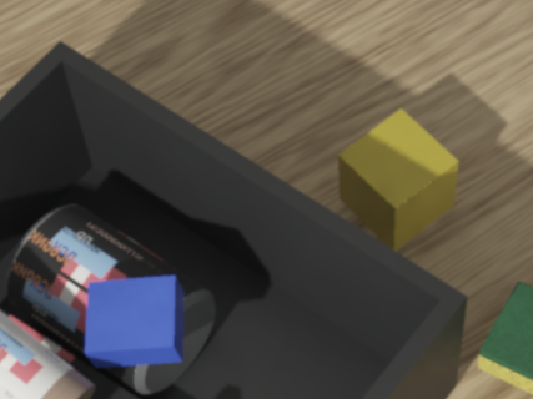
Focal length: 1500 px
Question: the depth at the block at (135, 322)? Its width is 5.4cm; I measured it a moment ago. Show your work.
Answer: True span = 5.4 cm (from the question)
Edge pixels: (87, 324), (183, 318)
Apparent span = √((183 − 87)² + (324 − 318)²) = 96 px
Distance = focal length × true span / apparent span = 1500 × 5.4 / 96 = 84.4 cm
